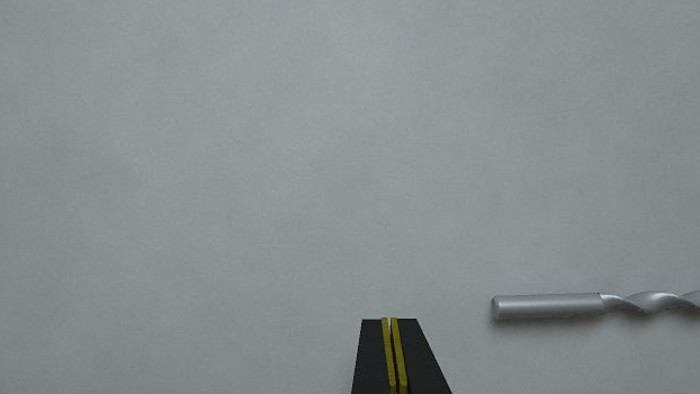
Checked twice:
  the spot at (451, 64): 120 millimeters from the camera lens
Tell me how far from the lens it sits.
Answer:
120 millimeters.
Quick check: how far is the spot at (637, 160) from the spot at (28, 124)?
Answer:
152 millimeters.
